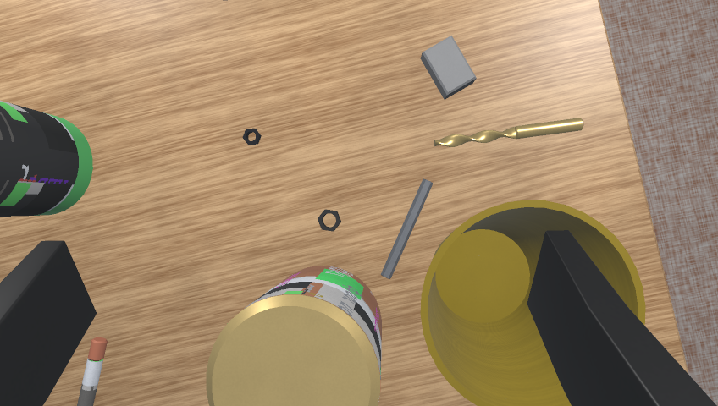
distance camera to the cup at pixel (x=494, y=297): 30.1 cm
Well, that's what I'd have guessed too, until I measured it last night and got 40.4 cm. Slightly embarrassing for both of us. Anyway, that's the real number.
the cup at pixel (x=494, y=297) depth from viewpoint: 40.4 cm
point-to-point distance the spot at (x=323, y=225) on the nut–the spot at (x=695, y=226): 152.4 cm
